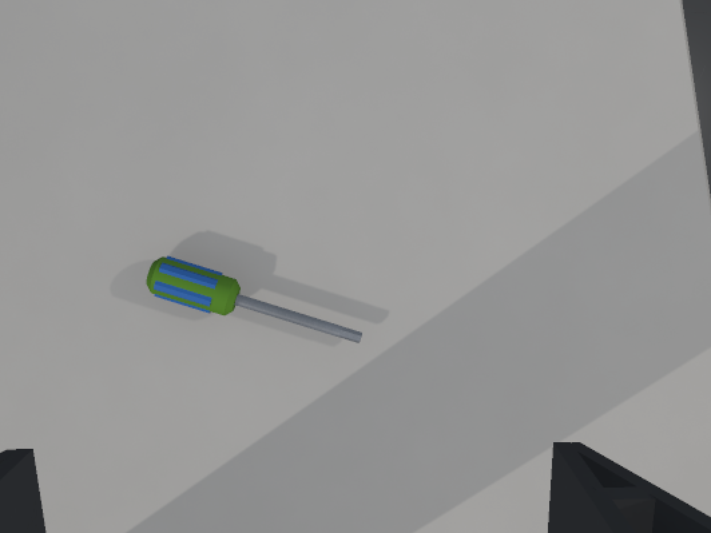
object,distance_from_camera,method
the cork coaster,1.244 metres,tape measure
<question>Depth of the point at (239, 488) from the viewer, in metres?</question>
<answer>~0.375 metres</answer>
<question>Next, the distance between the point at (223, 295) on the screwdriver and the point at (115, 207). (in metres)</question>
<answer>~0.07 metres</answer>
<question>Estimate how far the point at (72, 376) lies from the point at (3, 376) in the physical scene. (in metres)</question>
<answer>~0.034 metres</answer>
